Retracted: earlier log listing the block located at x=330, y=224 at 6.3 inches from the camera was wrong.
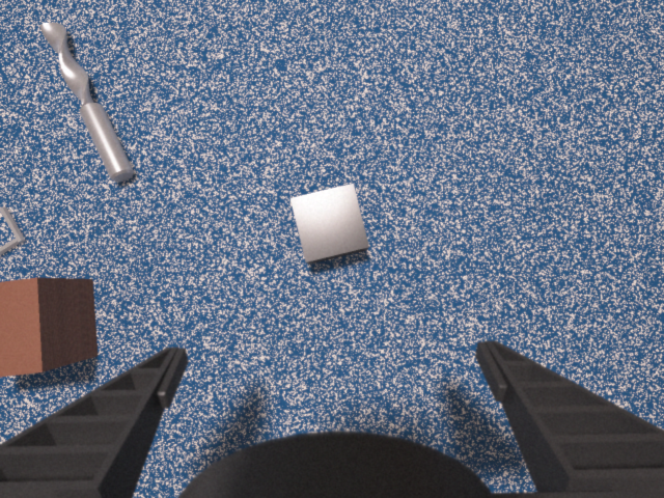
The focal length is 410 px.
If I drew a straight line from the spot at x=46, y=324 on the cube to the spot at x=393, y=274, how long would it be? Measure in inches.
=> 6.9 inches
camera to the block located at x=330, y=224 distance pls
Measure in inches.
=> 8.5 inches
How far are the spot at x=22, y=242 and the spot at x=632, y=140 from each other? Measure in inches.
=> 14 inches
